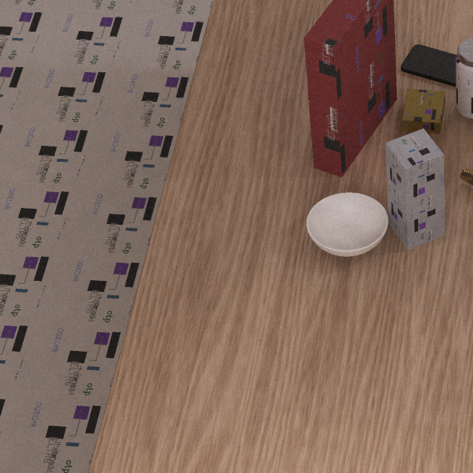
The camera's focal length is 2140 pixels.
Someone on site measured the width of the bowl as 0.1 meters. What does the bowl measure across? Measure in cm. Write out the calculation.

Physical span ~ 10.0 cm (from the question)
No estimate is needed, so the answer is 10.0 cm.
